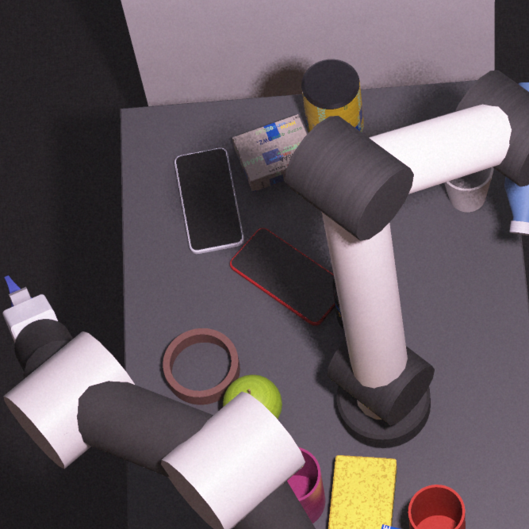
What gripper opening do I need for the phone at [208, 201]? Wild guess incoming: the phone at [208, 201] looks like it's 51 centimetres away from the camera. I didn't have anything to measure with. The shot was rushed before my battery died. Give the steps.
Depth ~ 289.5 cm
Opposite edges: (182, 205), (234, 195)
Apparent size = sqrt((234 - 182)**2 + (205 - 195)**2) = 53 px
Focal length ~ 2260 px
True size = depth * apparent size / focal length = 289.5 * 53 / 2260 = 6.8 cm
